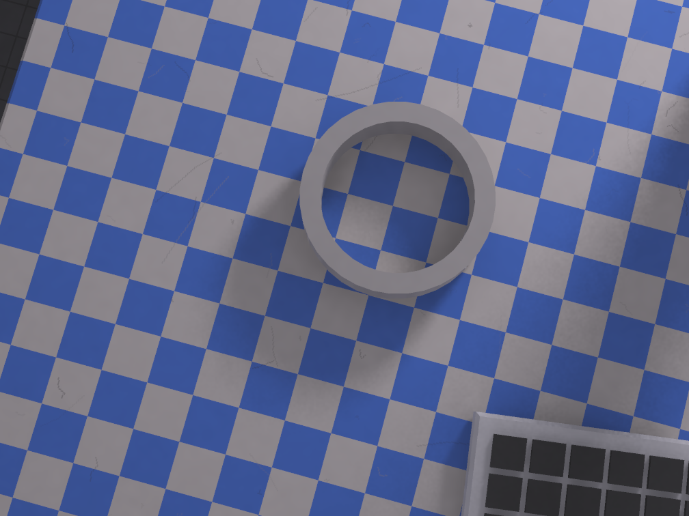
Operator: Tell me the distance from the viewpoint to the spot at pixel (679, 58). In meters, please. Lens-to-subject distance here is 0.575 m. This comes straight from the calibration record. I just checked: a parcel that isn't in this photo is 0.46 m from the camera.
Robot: 0.575 m
